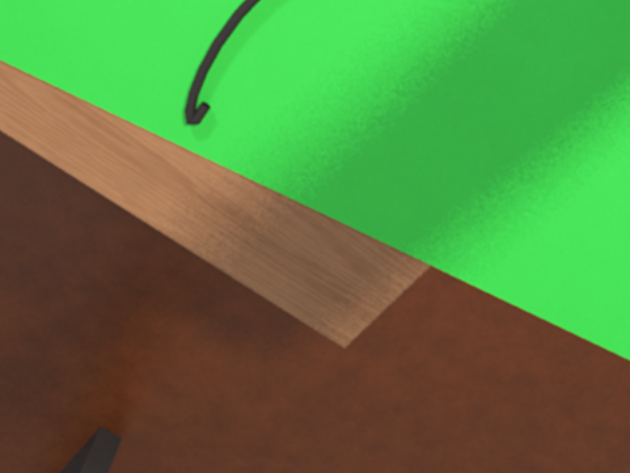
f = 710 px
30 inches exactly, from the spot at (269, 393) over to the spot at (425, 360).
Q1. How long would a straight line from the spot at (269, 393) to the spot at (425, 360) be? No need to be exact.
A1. Straight line: 30 inches.

